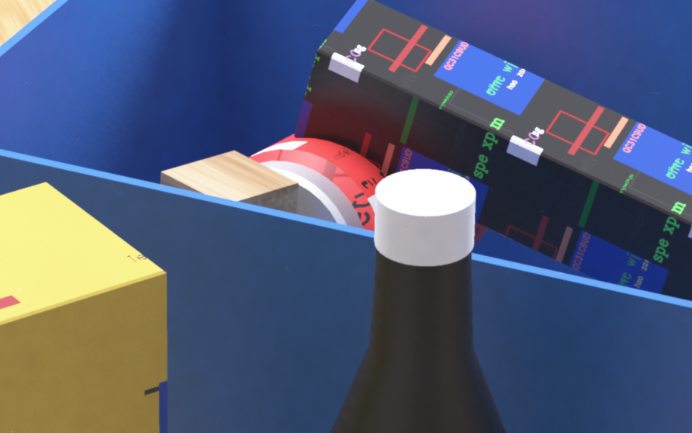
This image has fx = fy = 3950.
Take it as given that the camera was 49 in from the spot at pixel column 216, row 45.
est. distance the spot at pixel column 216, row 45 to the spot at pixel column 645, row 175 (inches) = 7.6
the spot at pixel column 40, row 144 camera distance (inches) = 44.8
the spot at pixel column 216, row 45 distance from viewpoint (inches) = 49
